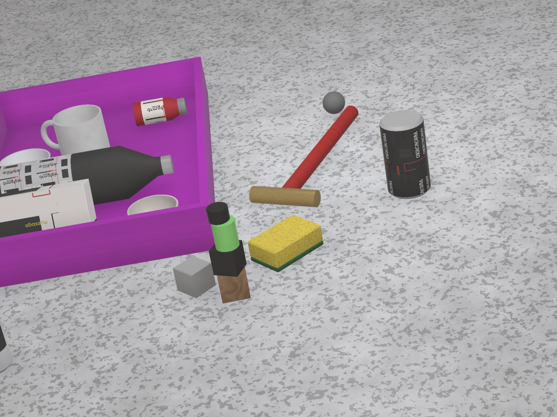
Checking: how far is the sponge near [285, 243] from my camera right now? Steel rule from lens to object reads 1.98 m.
1.98 m.
